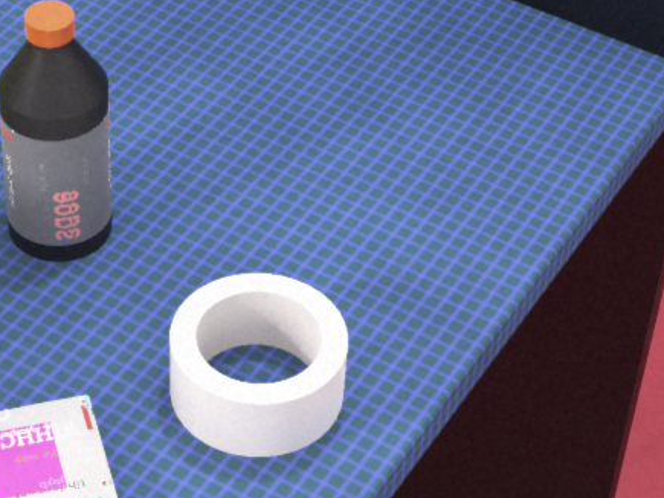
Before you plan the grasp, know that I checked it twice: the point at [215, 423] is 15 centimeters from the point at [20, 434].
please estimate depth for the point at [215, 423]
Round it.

roughly 158 centimeters

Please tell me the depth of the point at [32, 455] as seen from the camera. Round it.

roughly 155 centimeters

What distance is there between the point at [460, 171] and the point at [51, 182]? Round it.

roughly 38 centimeters

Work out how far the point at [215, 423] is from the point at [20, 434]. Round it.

15 centimeters

